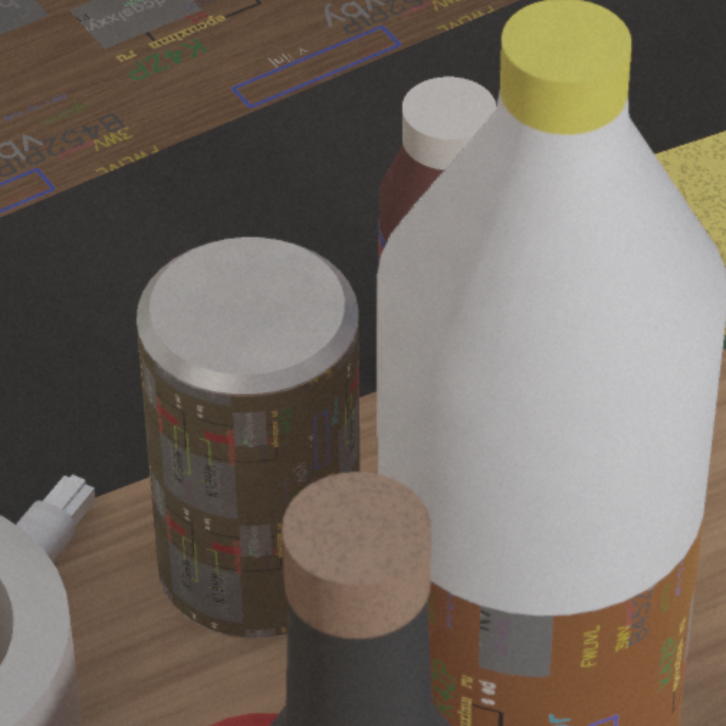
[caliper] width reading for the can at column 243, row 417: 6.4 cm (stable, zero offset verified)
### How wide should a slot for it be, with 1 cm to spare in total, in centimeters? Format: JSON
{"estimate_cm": 7.4}

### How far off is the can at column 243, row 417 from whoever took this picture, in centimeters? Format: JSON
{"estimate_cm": 89.2}

